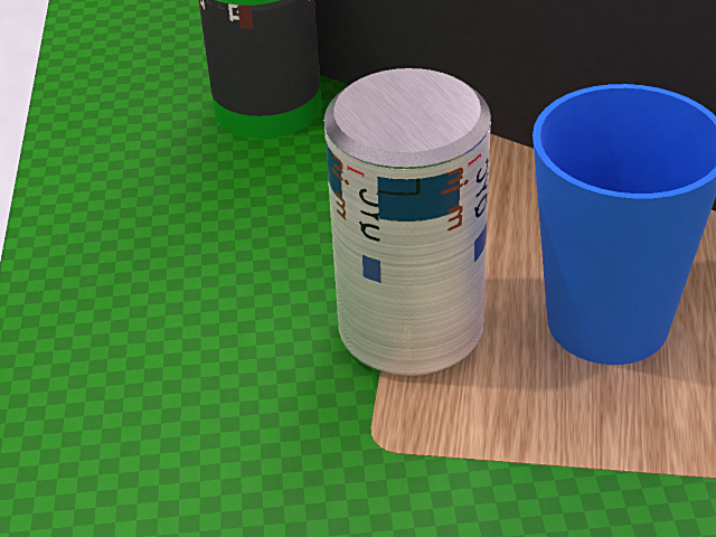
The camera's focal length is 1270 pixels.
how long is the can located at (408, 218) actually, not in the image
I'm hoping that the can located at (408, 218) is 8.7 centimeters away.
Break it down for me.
Depth ~ 53.7 cm
Endpoints: (407, 68), (407, 375)
Size in the image = 375 - 68 = 307 px
Real size = depth * size in the image / focal length = 53.7 * 307 / 1270 = 13.0 cm
